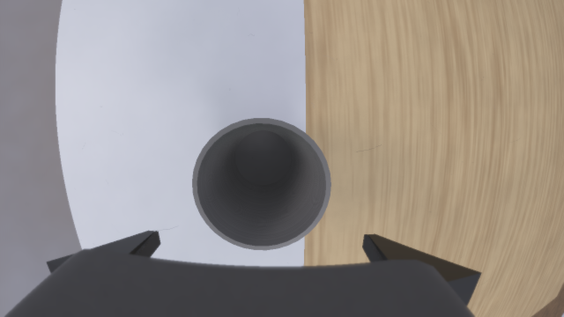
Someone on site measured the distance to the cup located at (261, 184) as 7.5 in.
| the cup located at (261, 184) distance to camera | 7.5 in |
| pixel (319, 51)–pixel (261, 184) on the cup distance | 4.2 in |
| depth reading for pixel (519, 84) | 7.5 in |
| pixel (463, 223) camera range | 8.6 in |
